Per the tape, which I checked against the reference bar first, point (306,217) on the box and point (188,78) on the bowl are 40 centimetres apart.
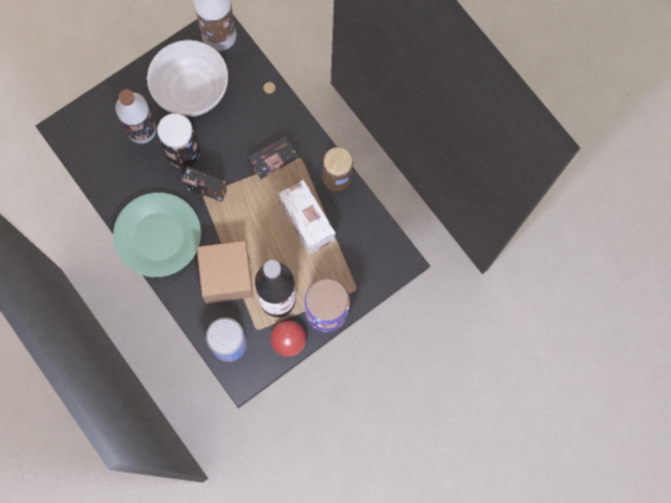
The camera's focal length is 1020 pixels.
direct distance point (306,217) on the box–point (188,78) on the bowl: 40 centimetres.
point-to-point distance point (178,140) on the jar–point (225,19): 27 centimetres.
